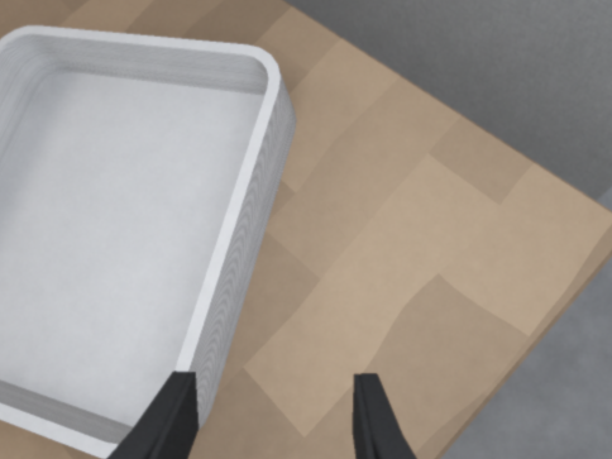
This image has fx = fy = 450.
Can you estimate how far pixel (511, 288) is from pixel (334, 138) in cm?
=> 11.3 cm
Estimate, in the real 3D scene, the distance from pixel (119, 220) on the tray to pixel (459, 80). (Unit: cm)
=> 62.1 cm
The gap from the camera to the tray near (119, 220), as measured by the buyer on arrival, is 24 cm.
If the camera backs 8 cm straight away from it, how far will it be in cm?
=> 32 cm
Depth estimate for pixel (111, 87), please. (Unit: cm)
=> 27 cm
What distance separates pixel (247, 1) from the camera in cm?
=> 27.6 cm
